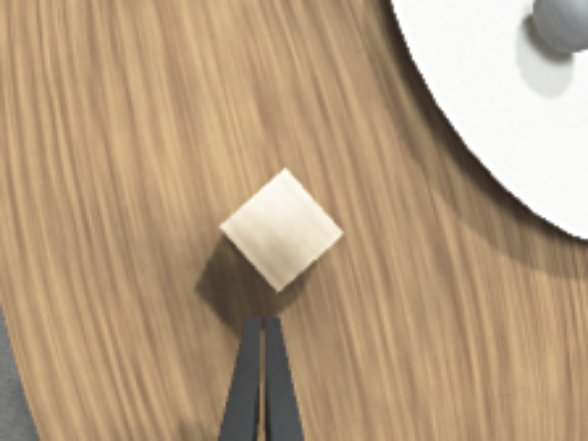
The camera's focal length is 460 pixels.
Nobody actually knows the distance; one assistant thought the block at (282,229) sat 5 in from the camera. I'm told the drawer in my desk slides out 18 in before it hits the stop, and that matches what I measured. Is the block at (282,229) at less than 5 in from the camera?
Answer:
no
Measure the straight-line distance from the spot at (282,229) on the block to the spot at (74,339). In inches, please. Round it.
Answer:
4 in
